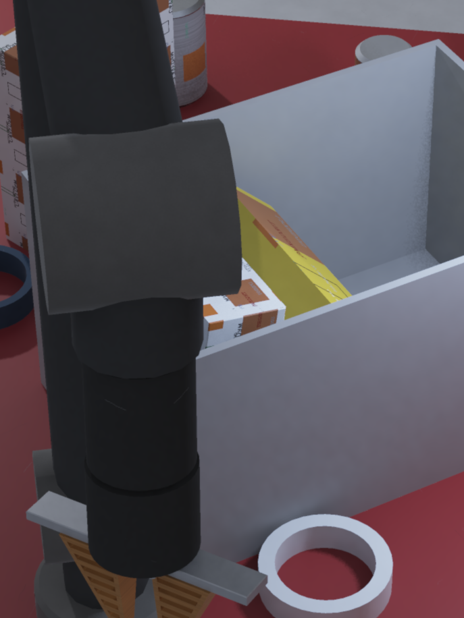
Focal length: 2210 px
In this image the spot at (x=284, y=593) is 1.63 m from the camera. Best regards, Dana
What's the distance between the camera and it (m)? 1.63 m
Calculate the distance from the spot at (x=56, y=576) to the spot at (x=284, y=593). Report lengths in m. 0.17 m
